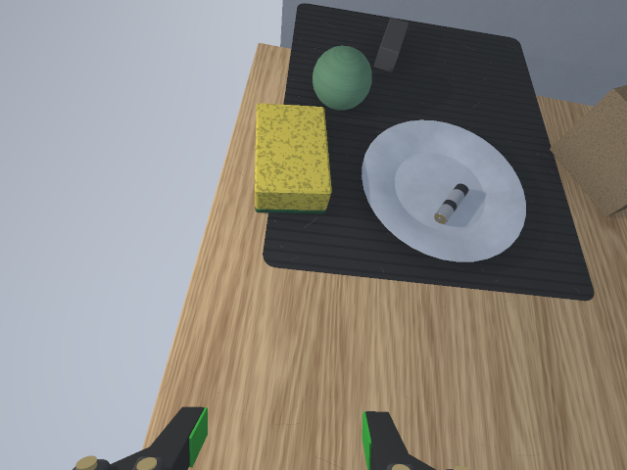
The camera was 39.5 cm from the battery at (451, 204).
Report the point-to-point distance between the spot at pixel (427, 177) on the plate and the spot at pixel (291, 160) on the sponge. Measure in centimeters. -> 16.4
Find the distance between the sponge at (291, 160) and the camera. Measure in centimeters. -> 36.7
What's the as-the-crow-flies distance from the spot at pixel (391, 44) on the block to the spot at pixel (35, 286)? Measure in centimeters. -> 134.6
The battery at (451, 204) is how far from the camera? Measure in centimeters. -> 39.5
